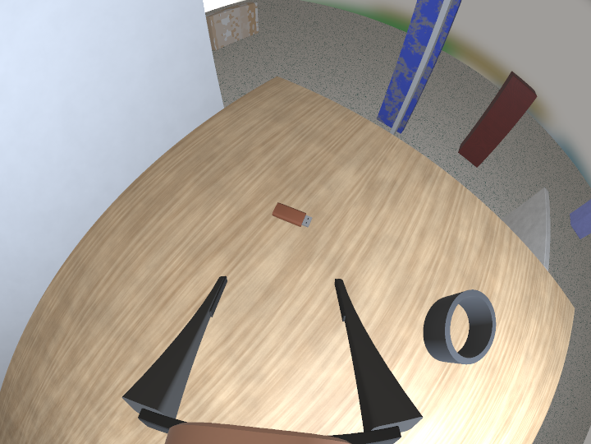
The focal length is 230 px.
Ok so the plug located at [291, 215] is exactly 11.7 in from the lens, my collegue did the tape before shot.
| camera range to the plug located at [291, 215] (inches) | 11.7 |
